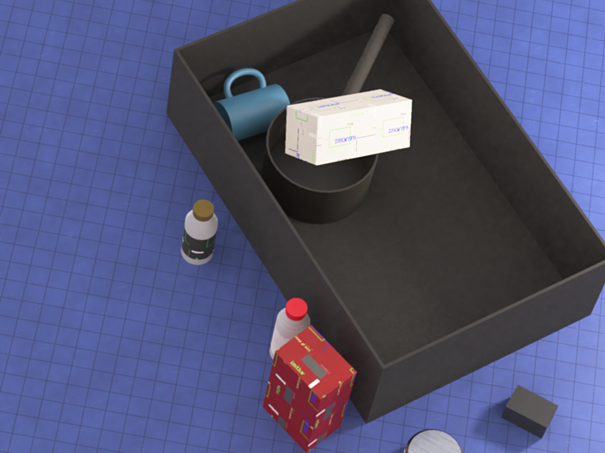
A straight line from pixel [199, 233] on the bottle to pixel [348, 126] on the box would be 0.27 m long.
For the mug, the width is 0.09 m.
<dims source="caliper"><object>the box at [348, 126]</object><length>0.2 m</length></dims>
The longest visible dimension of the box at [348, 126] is 0.2 m.
